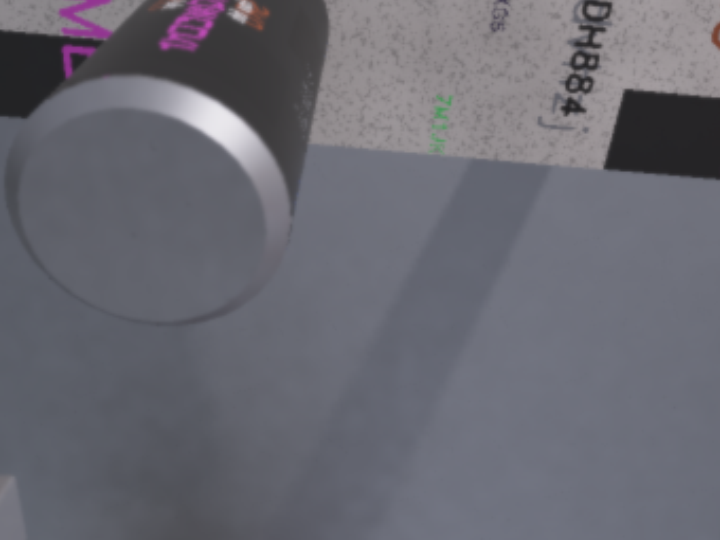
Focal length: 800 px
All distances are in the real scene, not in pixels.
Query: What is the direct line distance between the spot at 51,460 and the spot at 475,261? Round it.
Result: It comes to 89 cm.
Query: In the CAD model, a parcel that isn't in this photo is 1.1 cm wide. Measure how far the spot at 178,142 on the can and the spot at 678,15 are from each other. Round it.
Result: 19 cm or so.
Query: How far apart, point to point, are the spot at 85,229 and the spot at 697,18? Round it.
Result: Around 21 cm.
